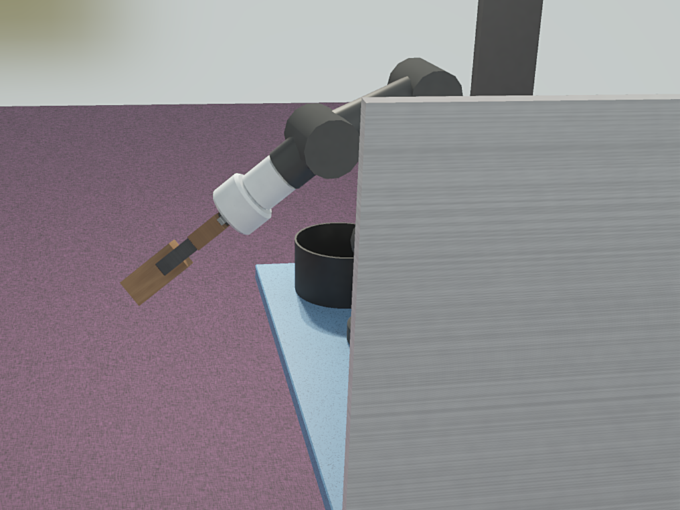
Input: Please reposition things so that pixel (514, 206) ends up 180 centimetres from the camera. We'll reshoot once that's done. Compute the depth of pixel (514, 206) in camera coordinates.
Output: 108.6 centimetres or so.
